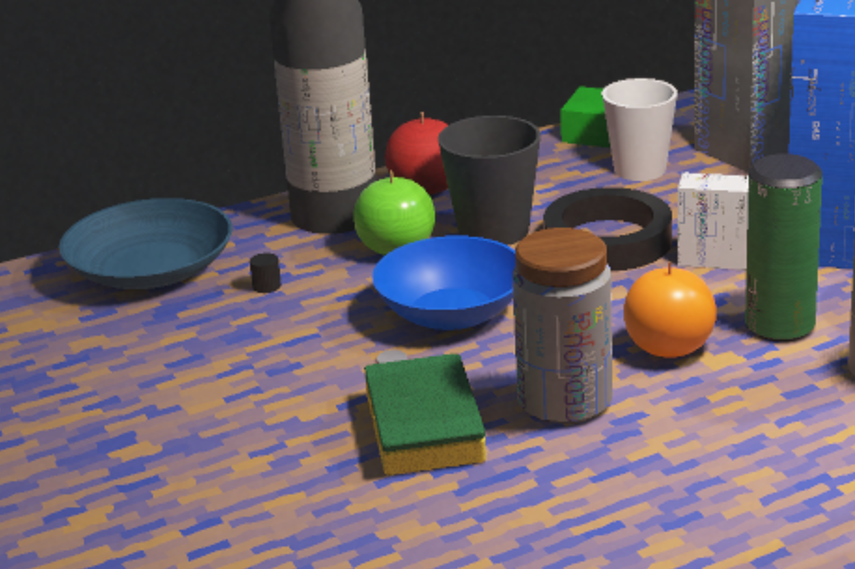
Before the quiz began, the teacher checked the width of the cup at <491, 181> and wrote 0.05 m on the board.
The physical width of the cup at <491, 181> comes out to 0.05 m.
